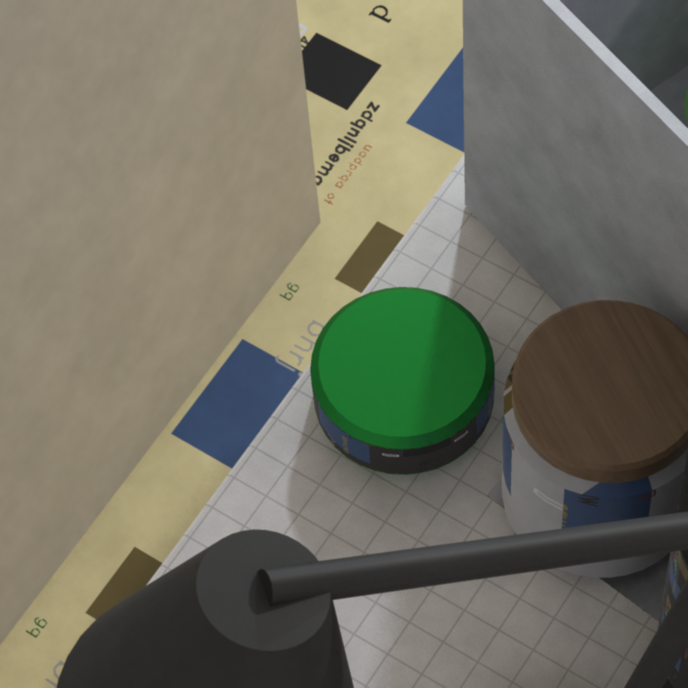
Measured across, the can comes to 84 millimeters.
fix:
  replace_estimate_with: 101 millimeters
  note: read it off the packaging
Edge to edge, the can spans 101 millimeters.
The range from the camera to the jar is 1204 millimeters.
